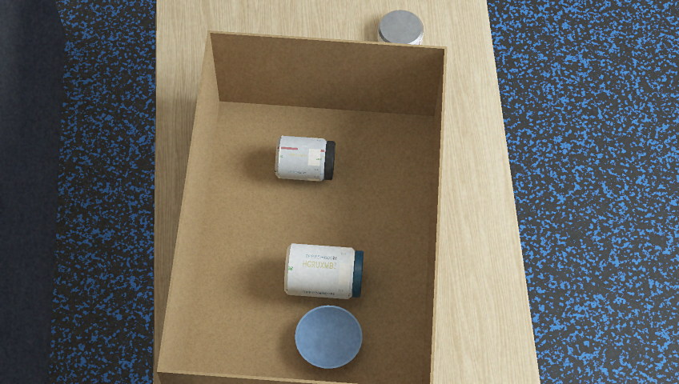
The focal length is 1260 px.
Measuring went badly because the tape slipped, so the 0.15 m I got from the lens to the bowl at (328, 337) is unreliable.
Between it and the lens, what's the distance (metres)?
2.08 m.
